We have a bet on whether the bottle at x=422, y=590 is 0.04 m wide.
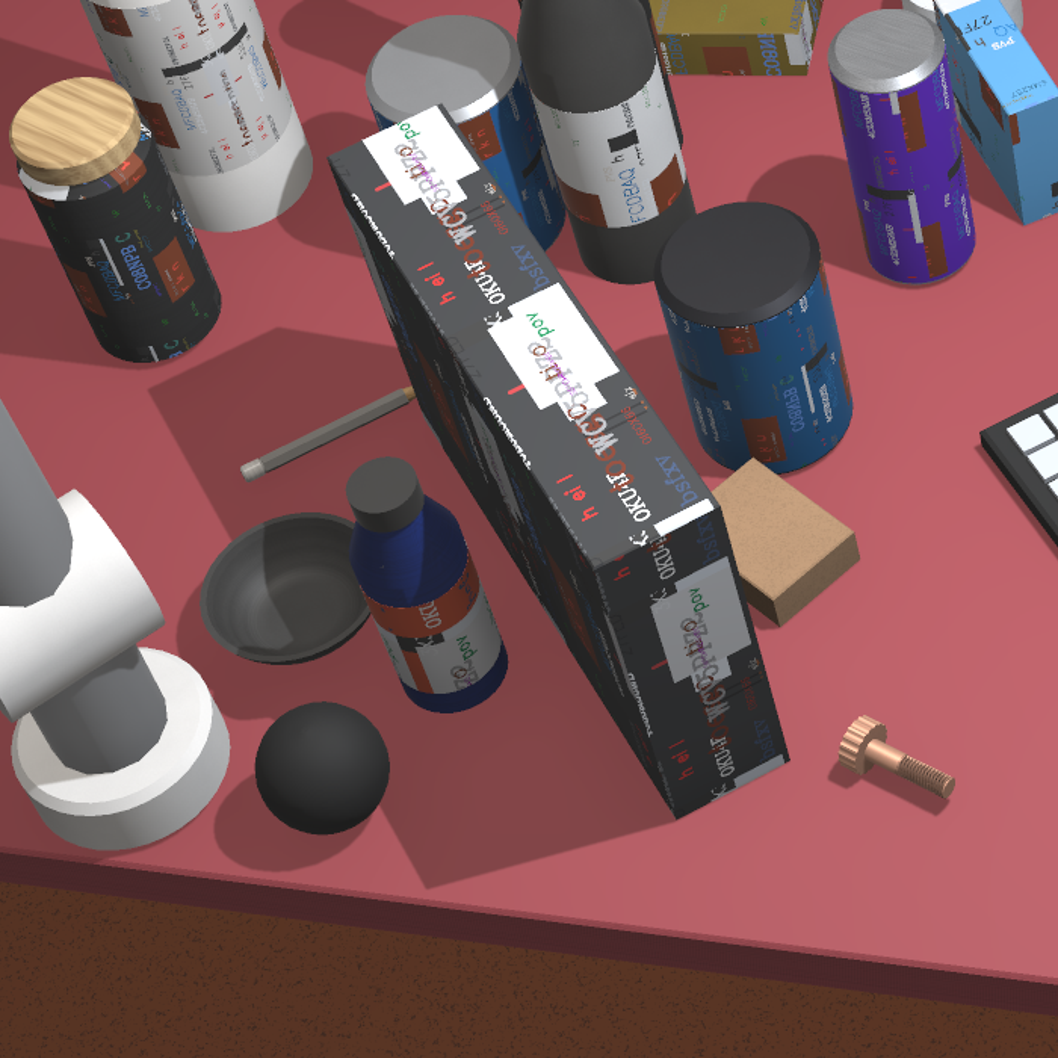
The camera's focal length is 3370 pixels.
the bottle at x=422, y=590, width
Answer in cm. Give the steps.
Depth ≈ 142.3 cm
Edge pixels: (367, 604), (473, 563)
Size in the image = √((473 - 367)² + (604 - 563)²) = 114 px
Actual size = depth · size in the image / focal length = 142.3 · 114 / 3370 = 4.8 cm
